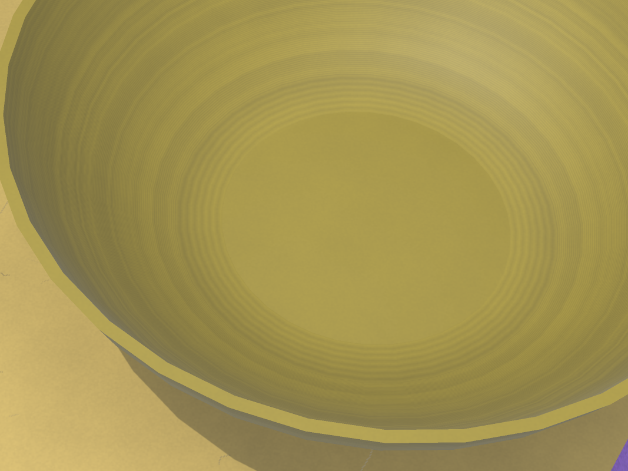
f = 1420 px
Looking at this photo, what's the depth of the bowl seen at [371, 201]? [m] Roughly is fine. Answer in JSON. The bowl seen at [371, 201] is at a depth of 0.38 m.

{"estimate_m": 0.38}

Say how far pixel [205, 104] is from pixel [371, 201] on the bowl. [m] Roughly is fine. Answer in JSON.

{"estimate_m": 0.05}

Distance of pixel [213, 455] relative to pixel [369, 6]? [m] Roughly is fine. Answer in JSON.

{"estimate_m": 0.14}

